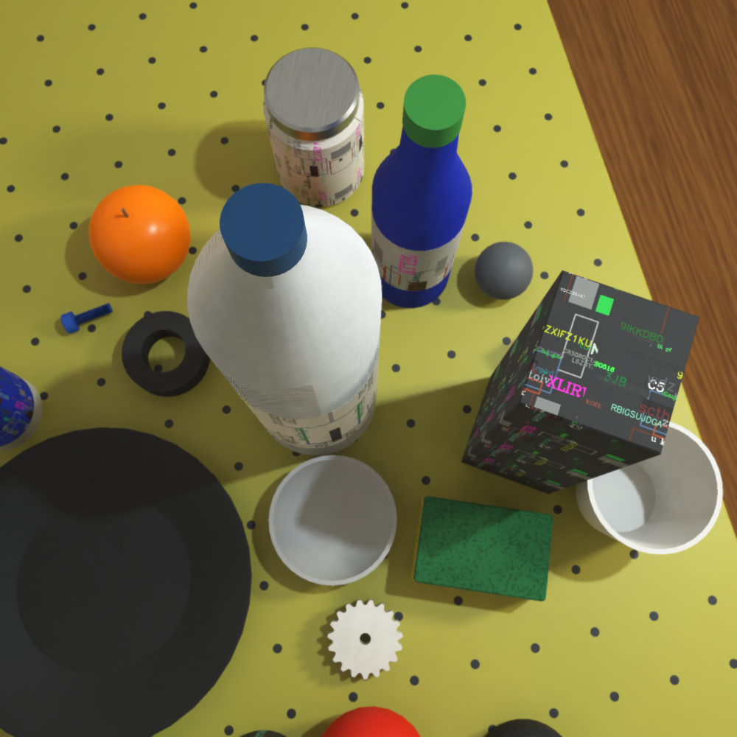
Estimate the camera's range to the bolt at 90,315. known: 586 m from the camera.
Roughly 586 millimetres. The 586 m figure must have the wrong number or unit.
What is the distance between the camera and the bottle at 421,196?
438 millimetres
